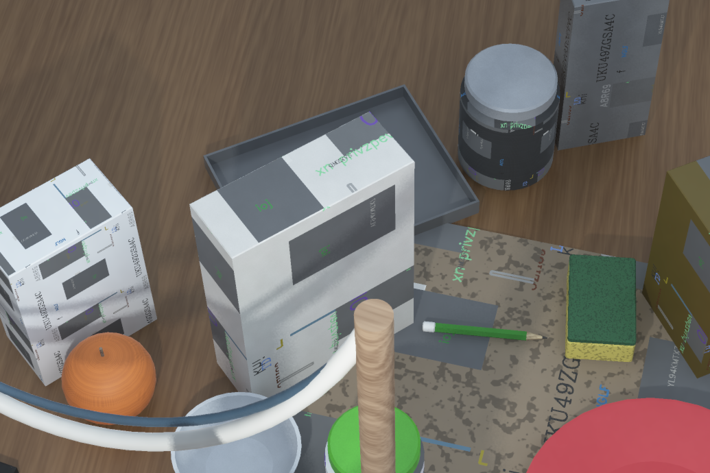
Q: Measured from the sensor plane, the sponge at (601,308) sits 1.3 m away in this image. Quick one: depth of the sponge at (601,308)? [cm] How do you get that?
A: Depth ≈ 130.0 cm (from the question)
No estimate is needed, so the answer is 130.0 cm.
